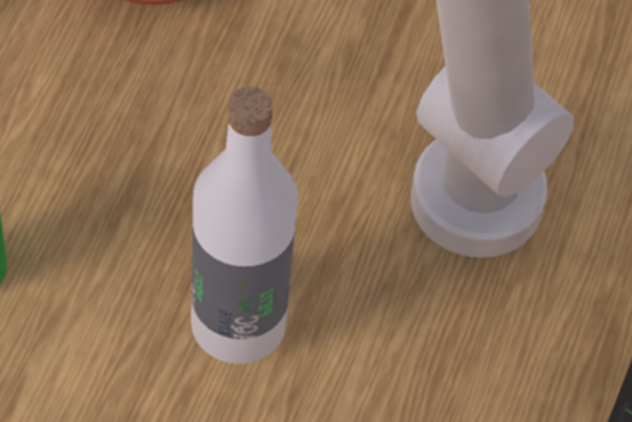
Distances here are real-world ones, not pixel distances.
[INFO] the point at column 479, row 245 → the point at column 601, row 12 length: 0.29 meters.
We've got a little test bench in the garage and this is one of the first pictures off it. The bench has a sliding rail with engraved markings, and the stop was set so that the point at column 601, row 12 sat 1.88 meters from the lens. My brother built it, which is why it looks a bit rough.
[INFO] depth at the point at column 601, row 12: 1.88 meters.
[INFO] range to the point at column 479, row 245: 1.72 meters.
